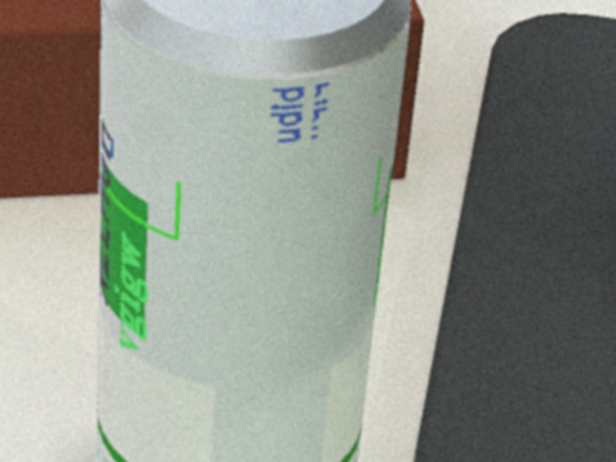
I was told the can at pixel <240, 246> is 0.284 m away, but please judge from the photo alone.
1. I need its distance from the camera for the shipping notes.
0.351 m
